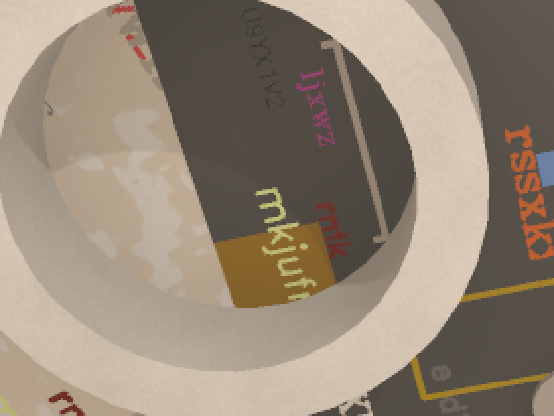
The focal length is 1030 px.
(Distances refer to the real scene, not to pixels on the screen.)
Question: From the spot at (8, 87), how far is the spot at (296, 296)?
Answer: Looks like 7.6 centimeters.

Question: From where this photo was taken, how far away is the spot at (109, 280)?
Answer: Roughly 22.3 centimeters from the viewpoint.

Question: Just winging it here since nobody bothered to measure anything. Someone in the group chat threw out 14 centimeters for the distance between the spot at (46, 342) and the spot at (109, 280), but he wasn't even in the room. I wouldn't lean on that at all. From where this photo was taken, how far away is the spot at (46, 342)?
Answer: Somewhere near 21.1 centimeters.

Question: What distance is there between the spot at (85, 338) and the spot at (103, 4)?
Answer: Close to 6.7 centimeters.

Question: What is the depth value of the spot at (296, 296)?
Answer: Roughly 22.7 centimeters.

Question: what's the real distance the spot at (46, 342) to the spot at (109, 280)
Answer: The distance is about 1.9 centimeters.

